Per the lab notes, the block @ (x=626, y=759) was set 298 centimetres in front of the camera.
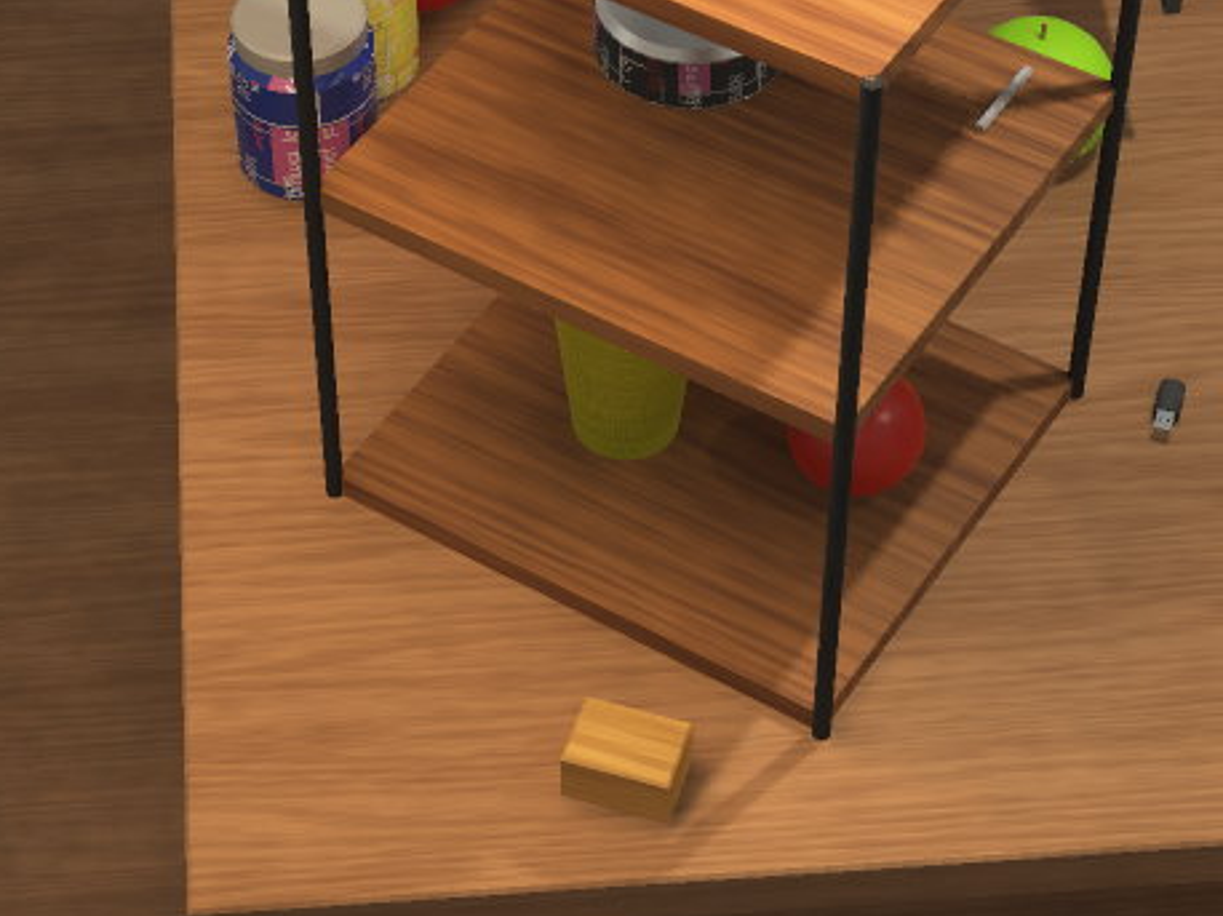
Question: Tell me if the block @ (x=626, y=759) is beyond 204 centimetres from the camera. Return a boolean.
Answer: true

